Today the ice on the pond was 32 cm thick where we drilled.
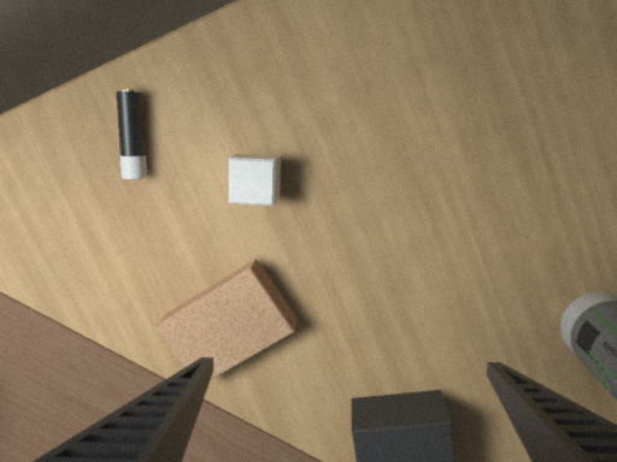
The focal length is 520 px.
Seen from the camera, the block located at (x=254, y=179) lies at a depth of 28.6 cm.
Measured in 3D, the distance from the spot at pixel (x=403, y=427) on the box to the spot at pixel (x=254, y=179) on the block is 16.8 cm.
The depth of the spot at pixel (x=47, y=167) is 32 cm.
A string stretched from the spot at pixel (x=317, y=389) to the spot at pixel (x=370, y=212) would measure 12.4 cm.
